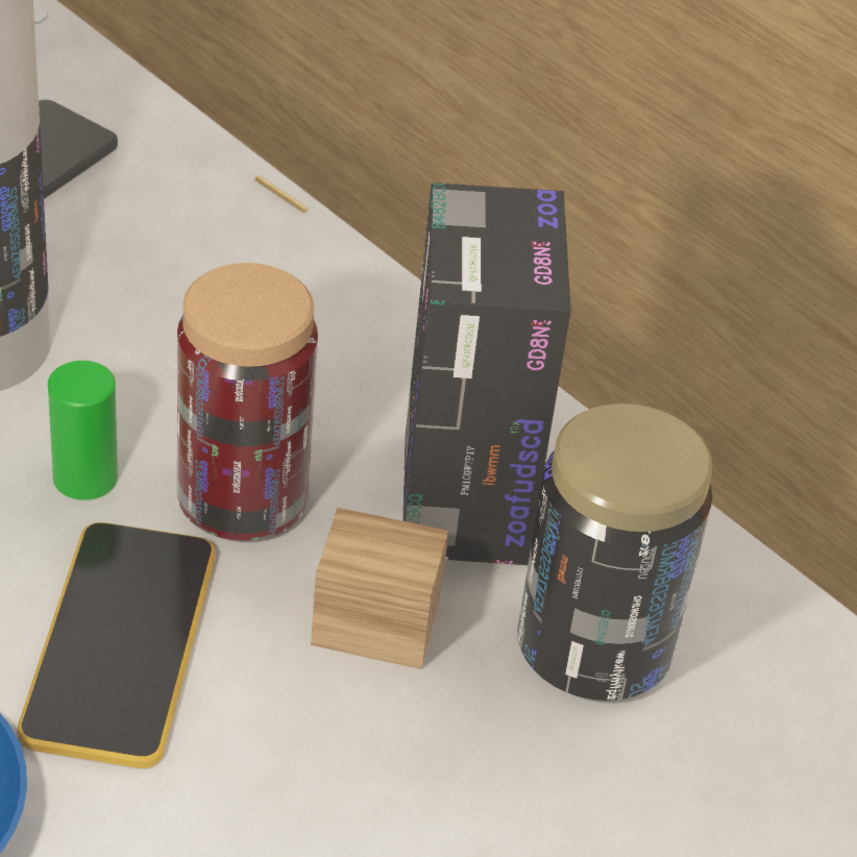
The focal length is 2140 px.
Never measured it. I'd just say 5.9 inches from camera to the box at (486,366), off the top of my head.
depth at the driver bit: 52.2 inches
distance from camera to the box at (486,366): 40 inches
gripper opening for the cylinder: 1.3 inches
